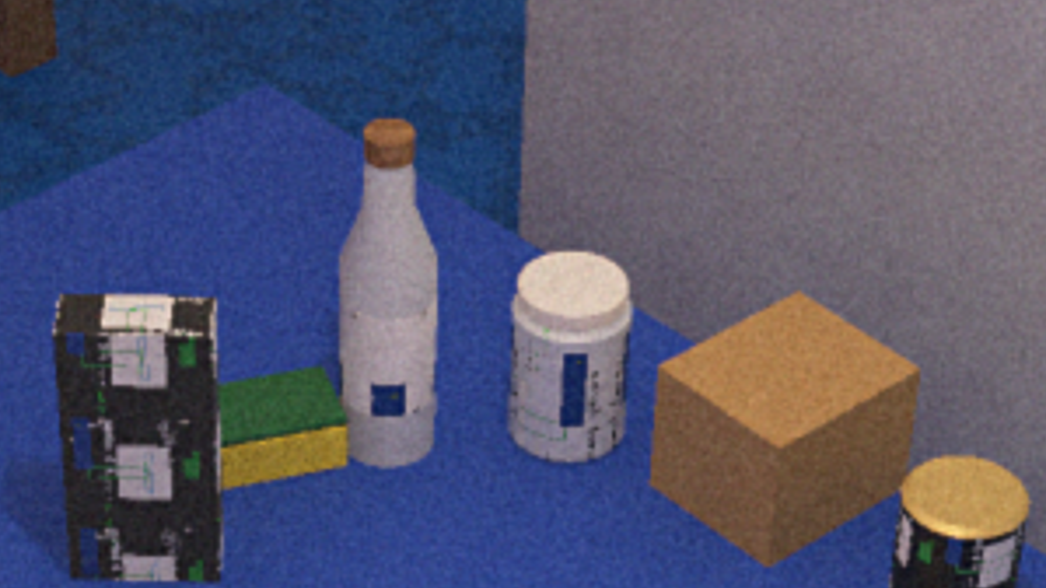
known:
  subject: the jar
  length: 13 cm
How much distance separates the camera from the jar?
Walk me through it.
Real span = 13.0 cm (from the question)
Edges: (566, 460), (574, 254)
Apparent span = sqrt((574 - 566)^2 + (460 - 254)^2) = 206 px
Focal length ≈ 3380 px
Depth = focal length * real span / apparent span = 3380 * 13.0 / 206 = 213.3 cm
